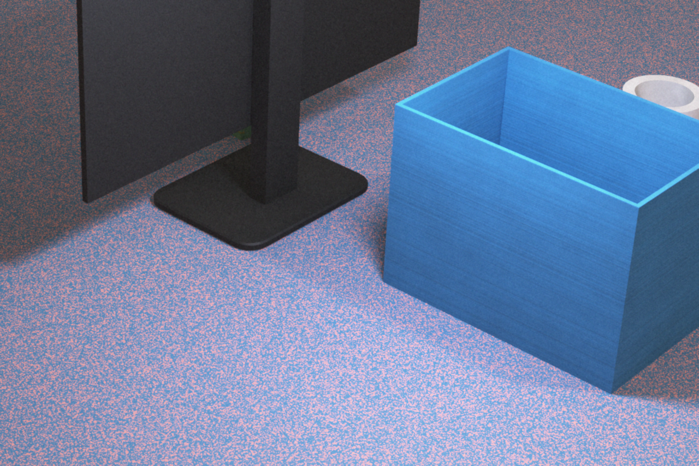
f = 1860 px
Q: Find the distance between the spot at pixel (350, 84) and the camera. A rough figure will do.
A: ~2.5 m
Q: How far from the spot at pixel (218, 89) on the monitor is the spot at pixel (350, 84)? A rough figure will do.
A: ~0.4 m
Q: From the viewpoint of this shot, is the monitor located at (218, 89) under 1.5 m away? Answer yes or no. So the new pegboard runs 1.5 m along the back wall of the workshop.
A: no
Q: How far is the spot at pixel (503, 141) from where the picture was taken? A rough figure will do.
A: ~2.1 m
